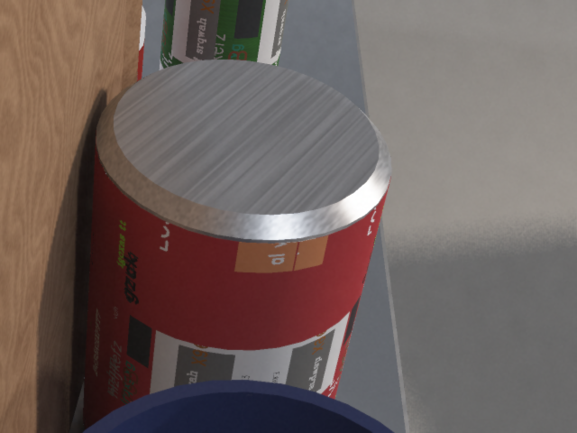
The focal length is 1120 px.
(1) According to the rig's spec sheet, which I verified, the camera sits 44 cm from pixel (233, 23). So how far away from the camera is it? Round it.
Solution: 44 cm.
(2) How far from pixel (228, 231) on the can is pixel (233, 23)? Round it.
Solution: 21 cm.
